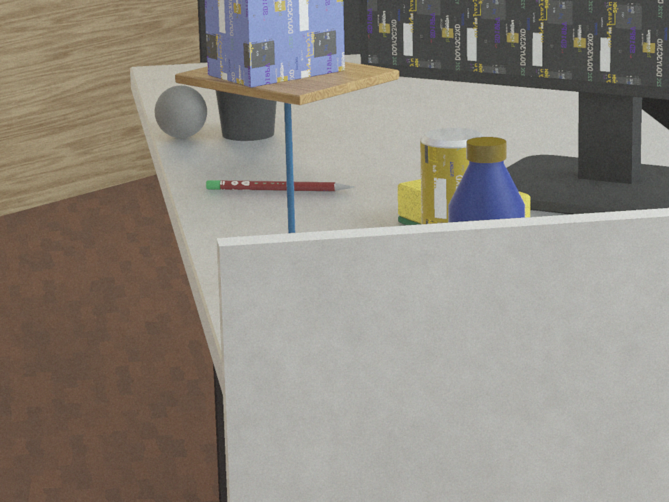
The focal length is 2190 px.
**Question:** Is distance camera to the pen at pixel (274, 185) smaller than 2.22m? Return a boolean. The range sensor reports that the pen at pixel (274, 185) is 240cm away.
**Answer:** false

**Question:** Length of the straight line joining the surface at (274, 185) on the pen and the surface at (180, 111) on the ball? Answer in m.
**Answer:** It comes to 0.26m.

